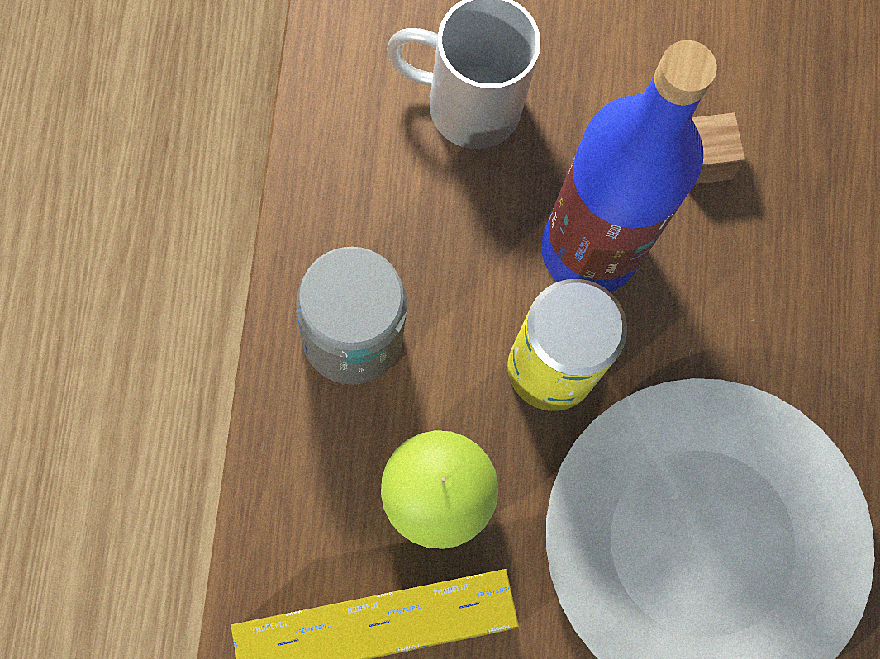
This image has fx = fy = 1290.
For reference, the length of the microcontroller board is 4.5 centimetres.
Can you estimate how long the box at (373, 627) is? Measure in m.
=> 0.189 metres.
